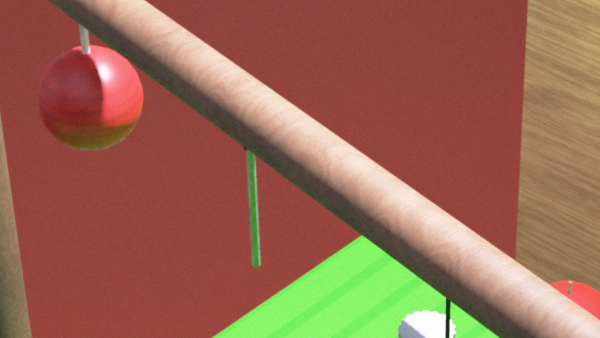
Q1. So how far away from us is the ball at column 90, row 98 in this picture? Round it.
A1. 0.75 meters

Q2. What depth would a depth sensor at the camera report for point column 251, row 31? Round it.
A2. 3.05 meters

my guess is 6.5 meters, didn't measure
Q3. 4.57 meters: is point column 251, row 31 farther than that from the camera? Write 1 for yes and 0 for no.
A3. 0

